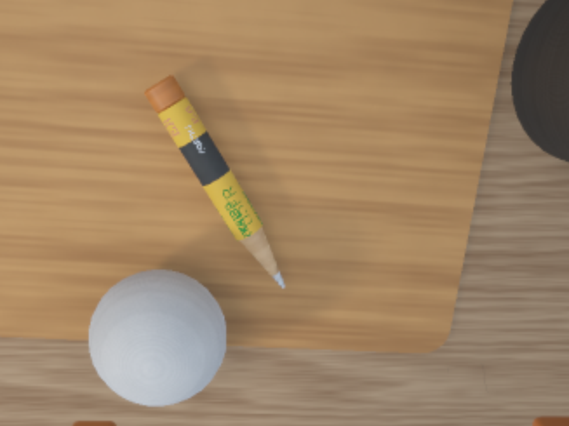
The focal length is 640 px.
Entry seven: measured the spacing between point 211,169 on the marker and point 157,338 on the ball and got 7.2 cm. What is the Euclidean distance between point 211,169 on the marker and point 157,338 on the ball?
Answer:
7.2 cm
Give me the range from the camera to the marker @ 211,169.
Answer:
26.2 cm
